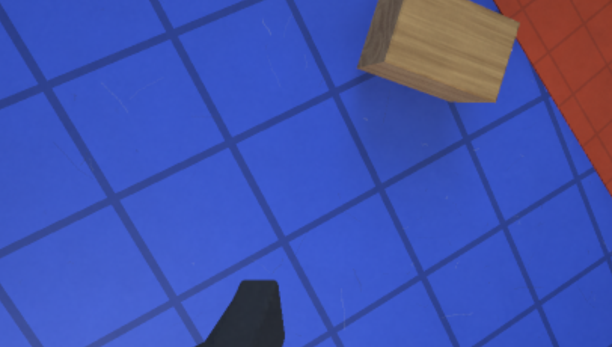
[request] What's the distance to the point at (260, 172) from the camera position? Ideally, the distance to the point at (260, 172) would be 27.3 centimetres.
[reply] 24.7 centimetres.
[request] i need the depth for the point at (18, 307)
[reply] 24.3 centimetres.
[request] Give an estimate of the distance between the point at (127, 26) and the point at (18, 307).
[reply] 12.6 centimetres.
